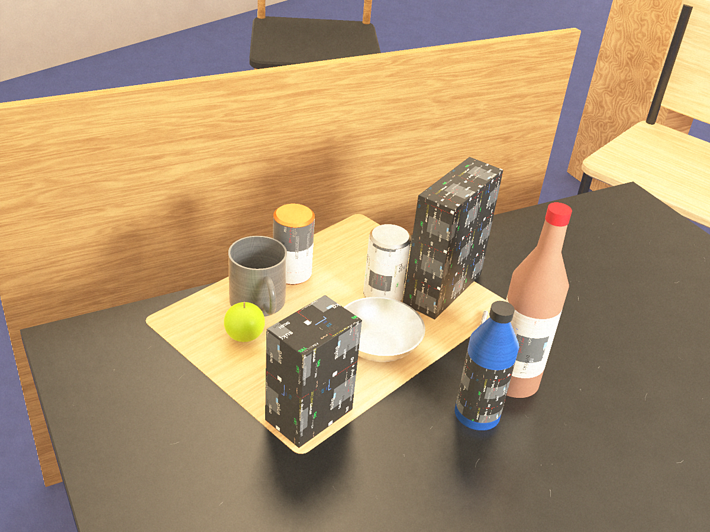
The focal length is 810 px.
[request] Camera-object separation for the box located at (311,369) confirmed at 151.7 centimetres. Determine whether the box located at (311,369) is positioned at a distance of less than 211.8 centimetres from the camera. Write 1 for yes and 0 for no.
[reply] 1
